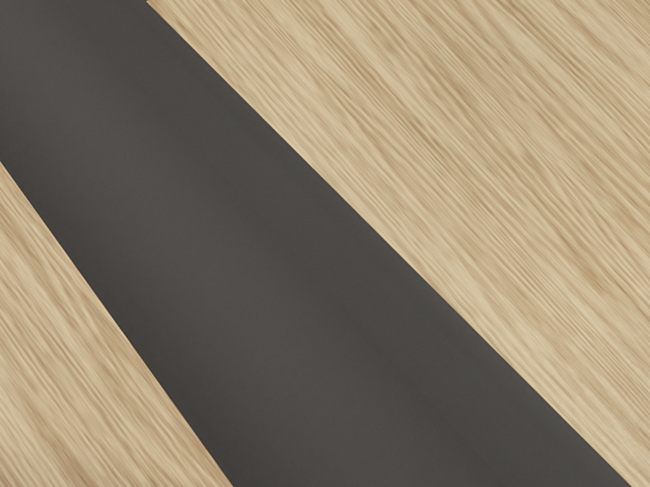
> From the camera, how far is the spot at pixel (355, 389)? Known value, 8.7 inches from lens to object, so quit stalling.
8.7 inches
